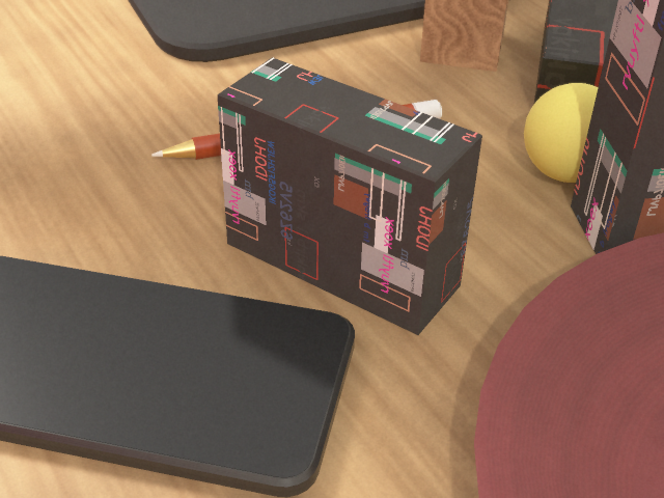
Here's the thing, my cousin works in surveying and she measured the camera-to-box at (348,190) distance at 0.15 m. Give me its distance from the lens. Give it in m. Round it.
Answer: 0.15
